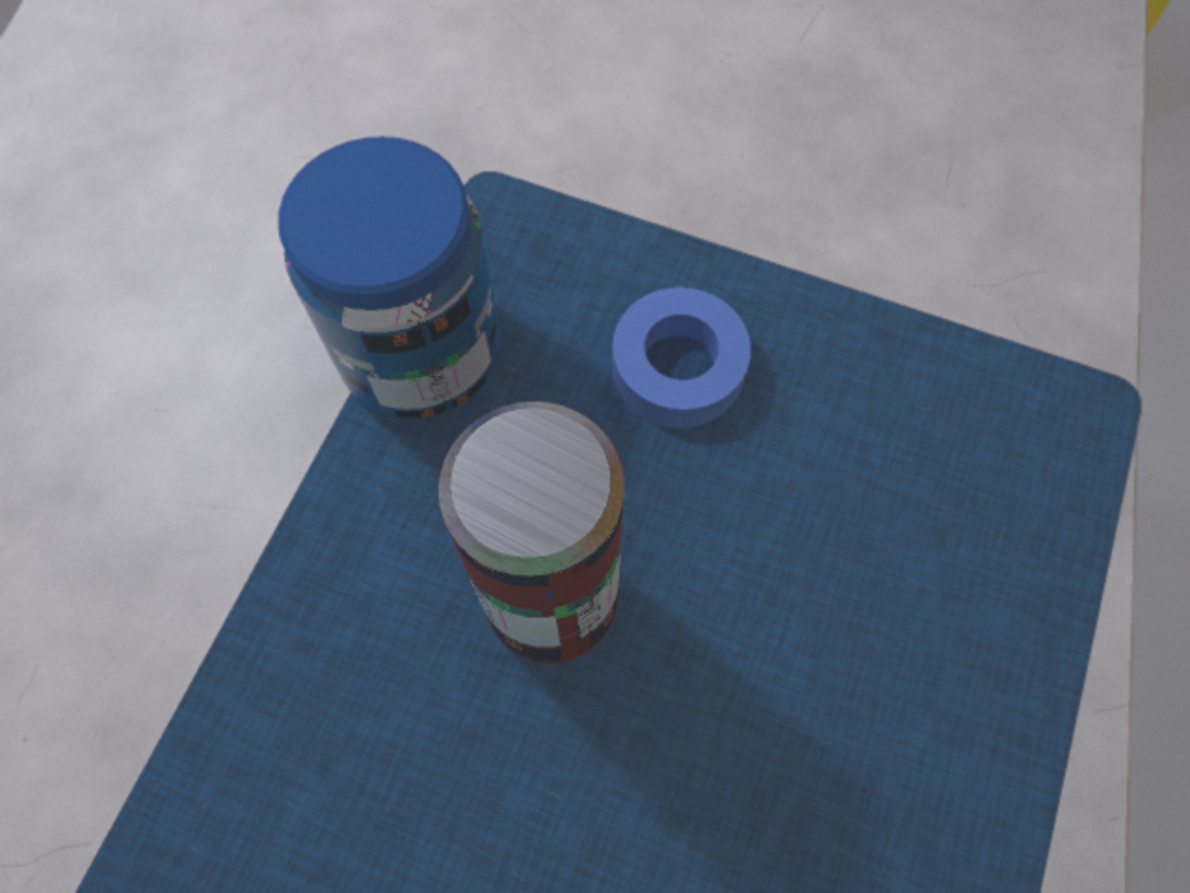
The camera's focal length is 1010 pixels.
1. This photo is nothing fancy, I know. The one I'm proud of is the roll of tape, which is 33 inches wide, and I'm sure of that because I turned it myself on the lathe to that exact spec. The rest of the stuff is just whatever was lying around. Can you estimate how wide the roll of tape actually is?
That 33 inches doesn't fit this picture. I'd estimate 2.3 inches.
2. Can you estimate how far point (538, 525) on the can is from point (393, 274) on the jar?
4.7 inches
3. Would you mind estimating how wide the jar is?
2.7 inches
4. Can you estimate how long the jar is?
4.6 inches
